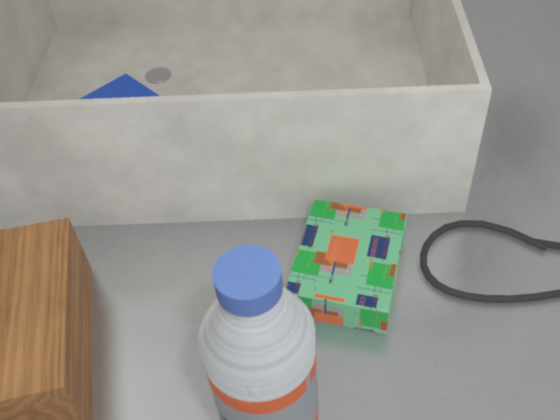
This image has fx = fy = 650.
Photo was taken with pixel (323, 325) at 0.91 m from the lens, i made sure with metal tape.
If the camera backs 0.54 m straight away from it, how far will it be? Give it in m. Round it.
1.45

